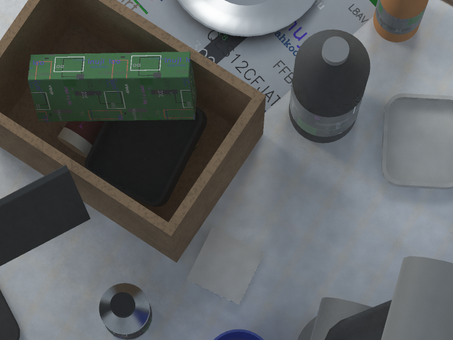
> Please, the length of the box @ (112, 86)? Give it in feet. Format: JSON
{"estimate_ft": 0.6}
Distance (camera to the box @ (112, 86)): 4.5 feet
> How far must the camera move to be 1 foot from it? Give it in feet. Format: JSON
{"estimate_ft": 3.5}
